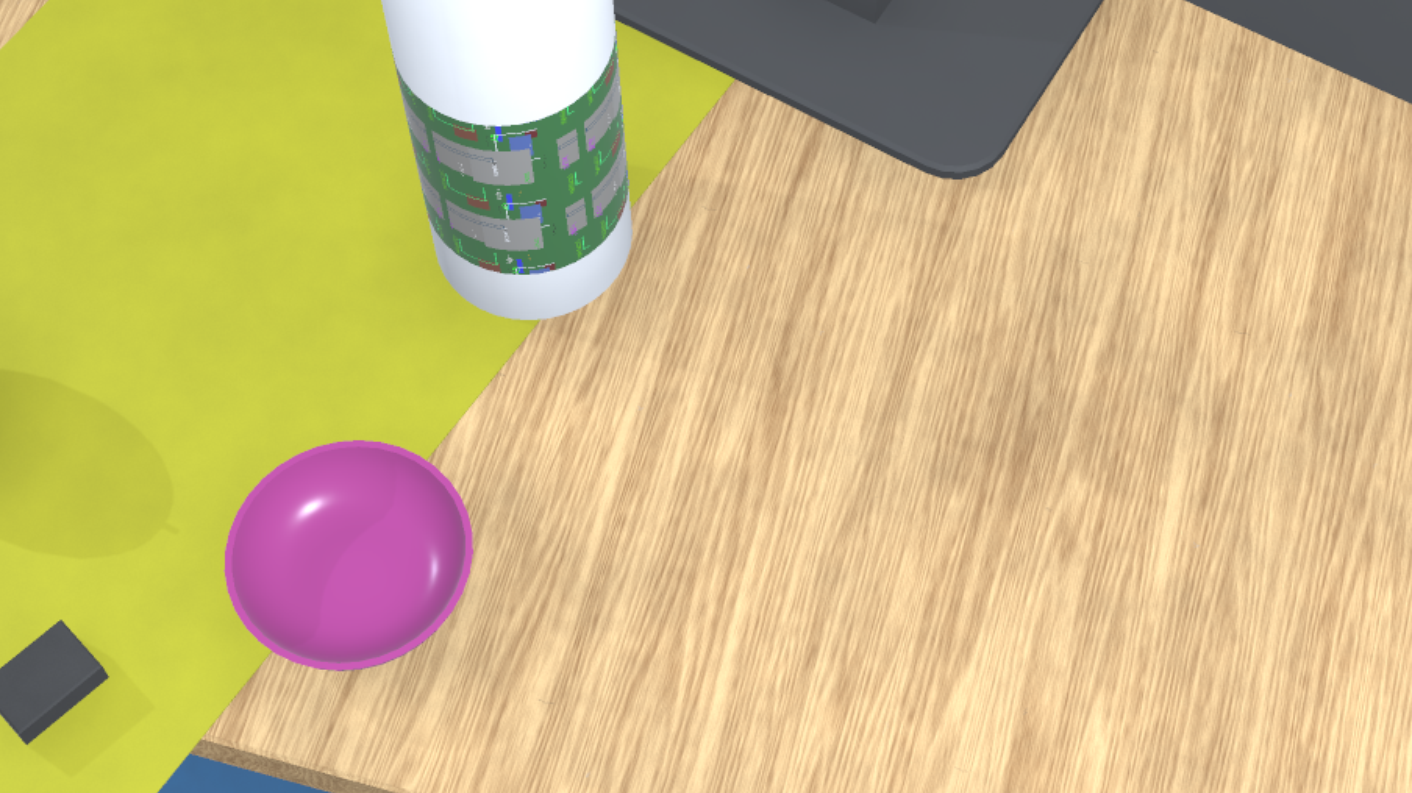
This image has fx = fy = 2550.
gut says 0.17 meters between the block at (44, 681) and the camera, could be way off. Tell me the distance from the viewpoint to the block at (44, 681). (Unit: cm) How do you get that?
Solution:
Real size ≈ 4.0 cm
Endpoints: (2, 715), (84, 648)
Apparent size = √((84 - 2)² + (715 - 648)²) = 106 px
Depth = focal length × real size / apparent size = 2550 × 4.0 / 106 = 96.2 cm
